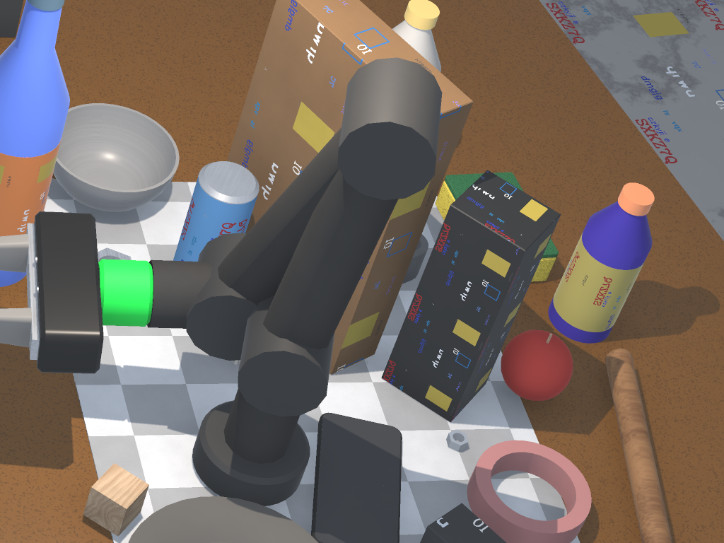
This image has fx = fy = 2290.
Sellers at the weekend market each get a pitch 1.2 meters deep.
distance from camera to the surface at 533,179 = 2.3 meters
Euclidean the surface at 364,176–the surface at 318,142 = 0.3 meters
